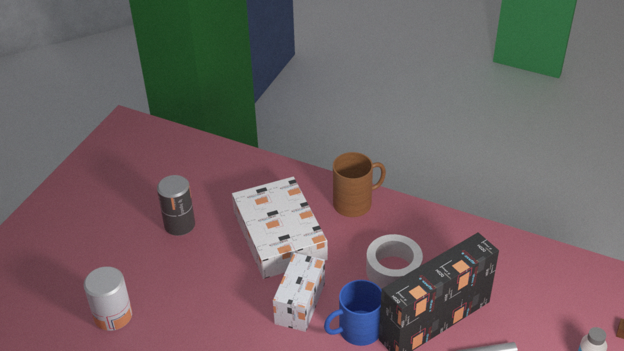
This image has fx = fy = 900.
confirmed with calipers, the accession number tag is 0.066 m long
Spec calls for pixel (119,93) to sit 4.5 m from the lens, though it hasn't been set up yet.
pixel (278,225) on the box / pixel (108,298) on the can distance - 0.38 m
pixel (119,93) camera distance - 3.63 m
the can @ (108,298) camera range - 1.66 m
